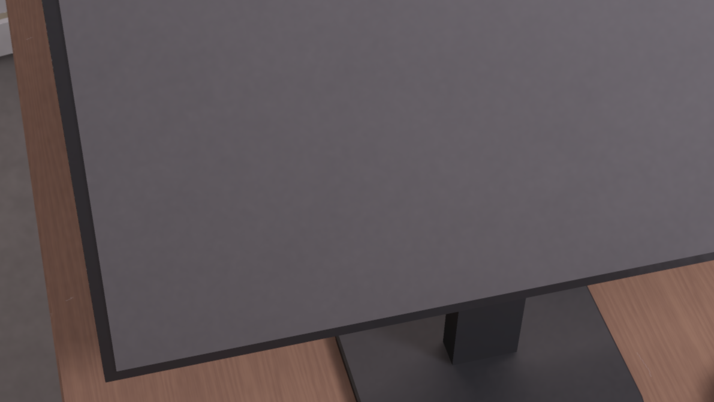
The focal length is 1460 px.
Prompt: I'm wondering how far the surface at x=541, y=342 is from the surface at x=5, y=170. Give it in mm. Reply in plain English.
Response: approx 1443 mm

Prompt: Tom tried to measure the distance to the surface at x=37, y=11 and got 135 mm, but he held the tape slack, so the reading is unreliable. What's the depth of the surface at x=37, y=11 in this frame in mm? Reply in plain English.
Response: 1479 mm or so.

